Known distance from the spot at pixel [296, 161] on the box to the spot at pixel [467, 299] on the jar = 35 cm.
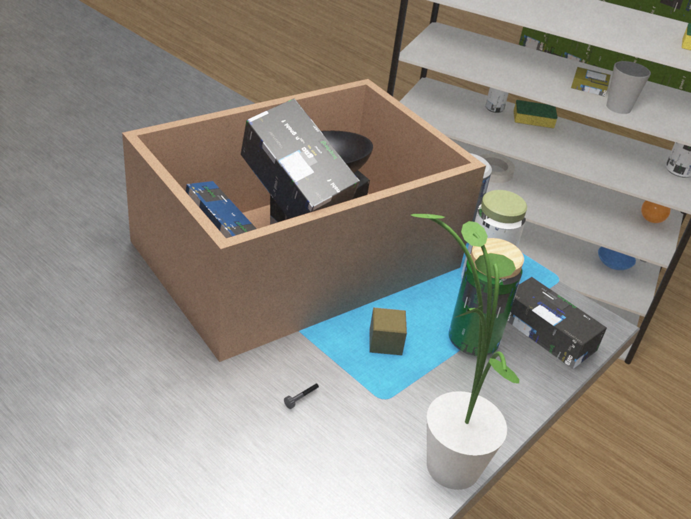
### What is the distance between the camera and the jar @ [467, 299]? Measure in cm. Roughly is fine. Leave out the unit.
129

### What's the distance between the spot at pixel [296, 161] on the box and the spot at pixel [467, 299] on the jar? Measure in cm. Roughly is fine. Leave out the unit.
35

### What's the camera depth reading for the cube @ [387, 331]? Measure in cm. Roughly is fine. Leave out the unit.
130

